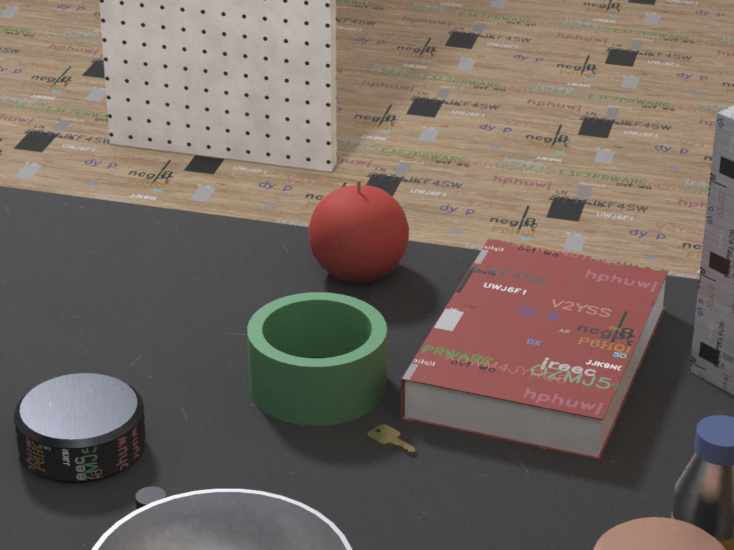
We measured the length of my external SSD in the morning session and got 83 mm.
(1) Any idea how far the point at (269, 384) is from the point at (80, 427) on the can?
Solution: 136 mm
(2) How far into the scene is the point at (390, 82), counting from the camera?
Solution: 3907 mm
